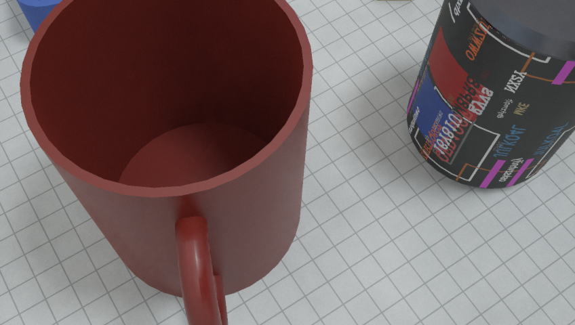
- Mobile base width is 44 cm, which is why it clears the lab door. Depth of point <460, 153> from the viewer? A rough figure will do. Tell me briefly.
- Somewhere near 27 cm.
